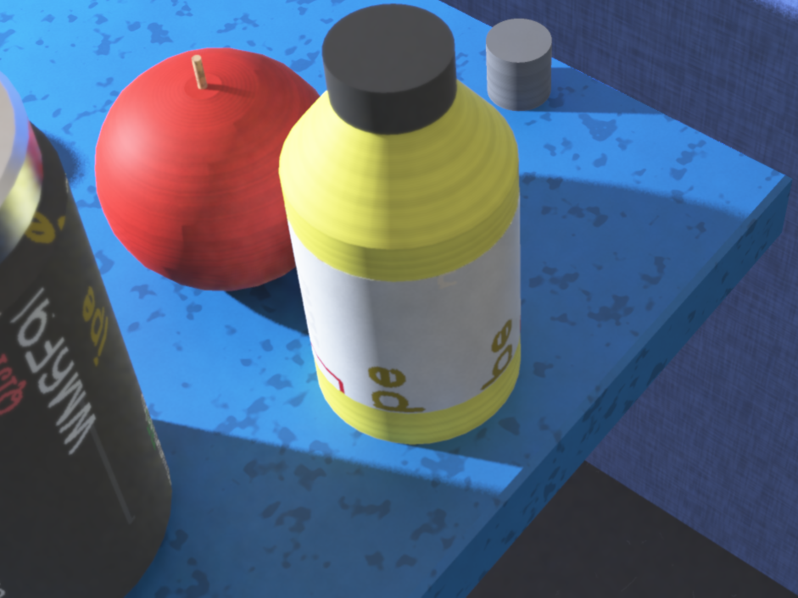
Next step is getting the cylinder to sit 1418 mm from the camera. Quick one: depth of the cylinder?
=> 469 mm
